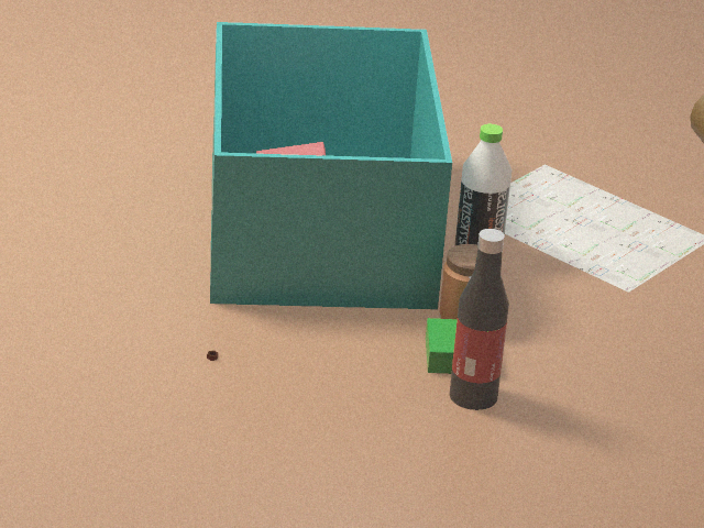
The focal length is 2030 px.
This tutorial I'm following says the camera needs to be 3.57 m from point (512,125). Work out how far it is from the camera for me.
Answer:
3.14 m
